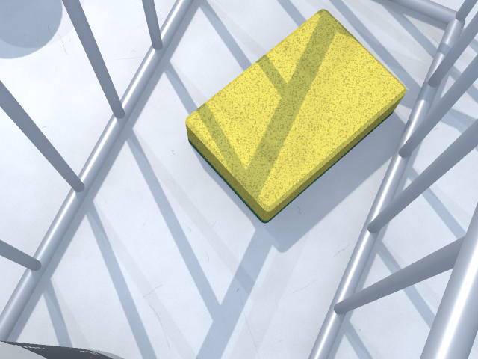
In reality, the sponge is 7 cm wide.
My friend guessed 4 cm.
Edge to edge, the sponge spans 7 cm.
